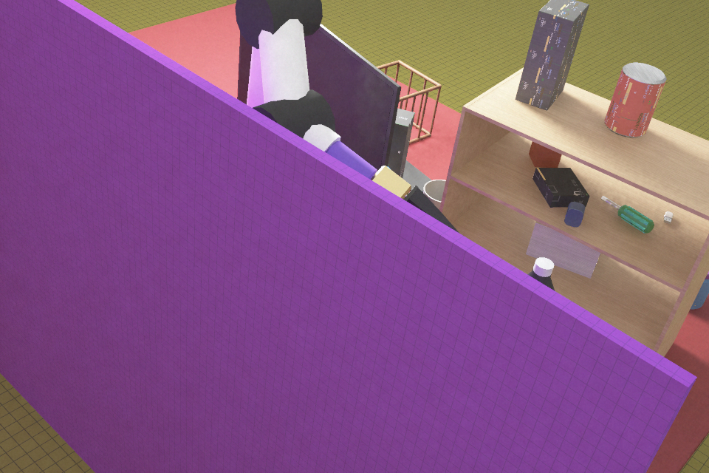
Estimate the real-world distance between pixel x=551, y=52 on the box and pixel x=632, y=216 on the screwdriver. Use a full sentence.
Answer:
Between pixel x=551, y=52 on the box and pixel x=632, y=216 on the screwdriver, the distance is 32 cm.
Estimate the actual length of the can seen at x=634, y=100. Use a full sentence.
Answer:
The longest visible dimension of the can seen at x=634, y=100 is 13 cm.
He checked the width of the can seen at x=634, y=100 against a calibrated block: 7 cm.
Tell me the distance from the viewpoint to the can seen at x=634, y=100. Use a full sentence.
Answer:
The z-distance from the camera to the can seen at x=634, y=100 is 136 cm.
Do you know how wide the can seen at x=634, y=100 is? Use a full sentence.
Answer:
Measured across, the can seen at x=634, y=100 comes to 7 cm.
